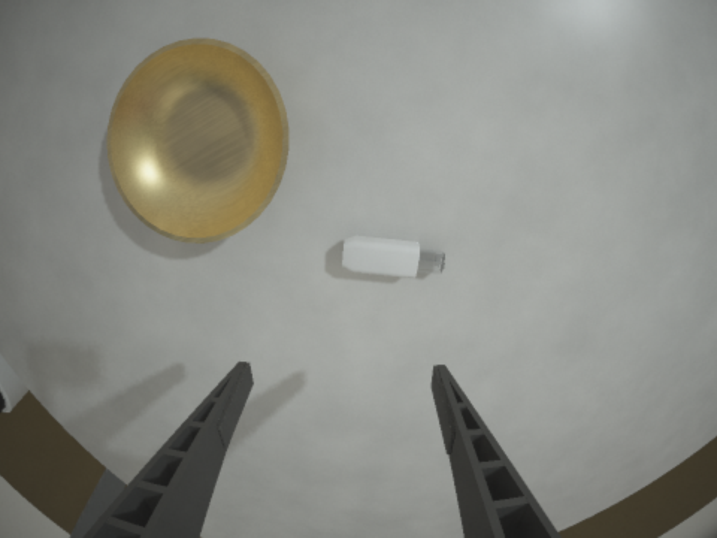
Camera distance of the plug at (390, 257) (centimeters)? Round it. Roughly 19 cm
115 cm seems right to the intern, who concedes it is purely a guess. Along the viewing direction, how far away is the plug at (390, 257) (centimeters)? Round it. Roughly 19 cm
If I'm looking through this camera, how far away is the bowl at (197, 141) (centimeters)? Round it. Roughly 18 cm
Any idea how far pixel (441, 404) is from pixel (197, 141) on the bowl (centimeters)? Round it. Roughly 17 cm
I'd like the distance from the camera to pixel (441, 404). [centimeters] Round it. Roughly 12 cm
